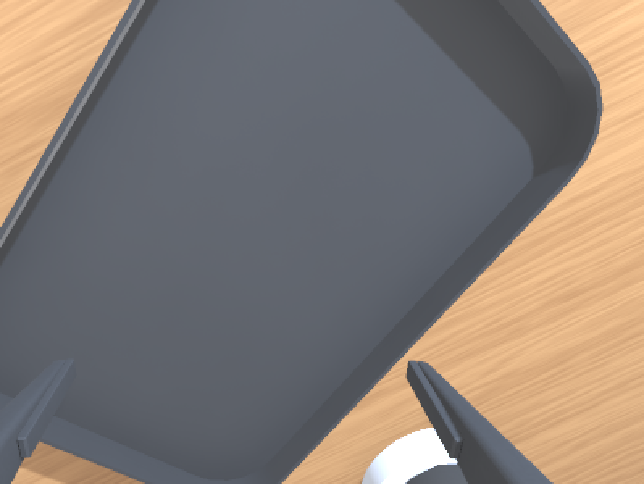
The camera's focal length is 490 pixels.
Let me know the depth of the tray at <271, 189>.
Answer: ~8.9 inches.
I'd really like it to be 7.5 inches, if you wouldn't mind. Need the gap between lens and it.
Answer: ~8.9 inches.
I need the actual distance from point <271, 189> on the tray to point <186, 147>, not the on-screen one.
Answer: ~1.7 inches.
